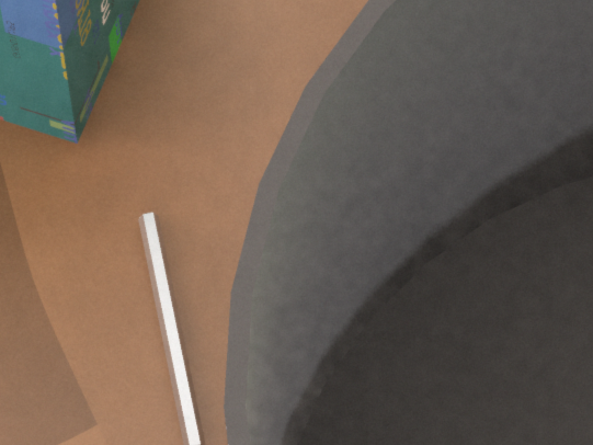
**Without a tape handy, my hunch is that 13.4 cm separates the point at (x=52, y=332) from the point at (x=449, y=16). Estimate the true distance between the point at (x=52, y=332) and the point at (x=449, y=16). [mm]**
~118 millimetres.

